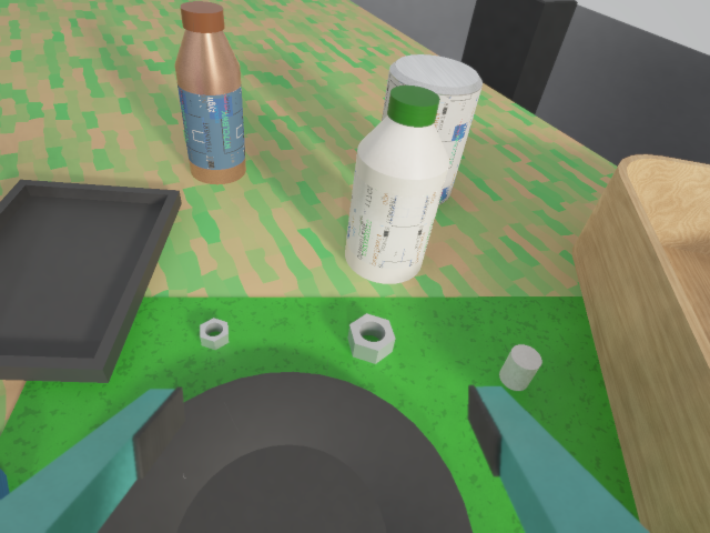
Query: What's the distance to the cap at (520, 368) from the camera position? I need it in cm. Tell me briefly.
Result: About 27.2cm from the camera.
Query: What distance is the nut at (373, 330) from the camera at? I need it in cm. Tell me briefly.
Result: Estimated at 30.1cm.
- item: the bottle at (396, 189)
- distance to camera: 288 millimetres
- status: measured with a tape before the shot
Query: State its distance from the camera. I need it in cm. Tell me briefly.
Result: 28.8cm from the camera.
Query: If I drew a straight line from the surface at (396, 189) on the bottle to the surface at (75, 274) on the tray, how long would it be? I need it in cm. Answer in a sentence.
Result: I get 21.9cm.
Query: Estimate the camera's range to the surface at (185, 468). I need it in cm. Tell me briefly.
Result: Depth: 22.2cm.
